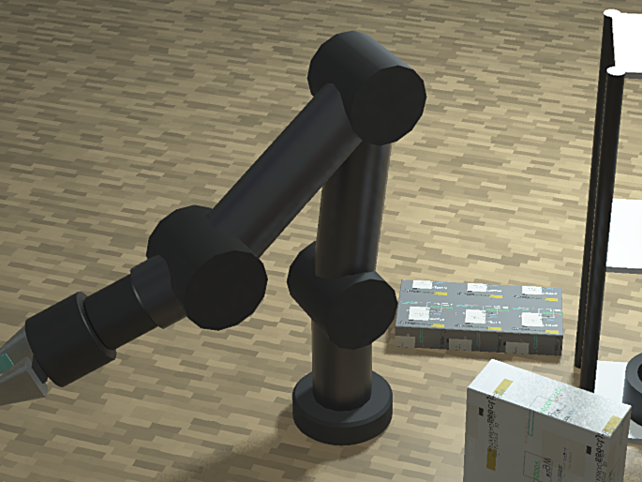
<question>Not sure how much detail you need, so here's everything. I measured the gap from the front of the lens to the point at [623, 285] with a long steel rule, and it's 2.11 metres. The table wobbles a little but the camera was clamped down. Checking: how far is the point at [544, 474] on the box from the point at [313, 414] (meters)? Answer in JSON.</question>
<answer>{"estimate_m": 0.35}</answer>
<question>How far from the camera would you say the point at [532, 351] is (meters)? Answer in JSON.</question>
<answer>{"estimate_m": 1.97}</answer>
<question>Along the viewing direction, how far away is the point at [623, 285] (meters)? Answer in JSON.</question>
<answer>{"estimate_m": 2.11}</answer>
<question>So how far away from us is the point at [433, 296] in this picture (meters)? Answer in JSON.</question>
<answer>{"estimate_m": 2.03}</answer>
